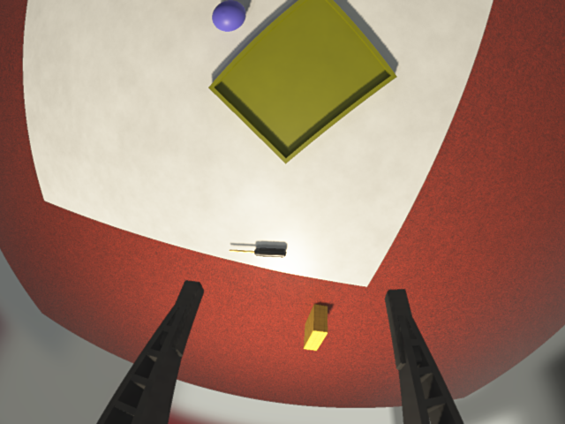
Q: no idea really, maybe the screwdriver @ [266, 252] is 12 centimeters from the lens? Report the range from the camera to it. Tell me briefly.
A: The camera is 46.8 centimeters from the screwdriver @ [266, 252].
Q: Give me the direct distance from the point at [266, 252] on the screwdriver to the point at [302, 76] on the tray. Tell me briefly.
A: Straight line: 30.2 centimeters.
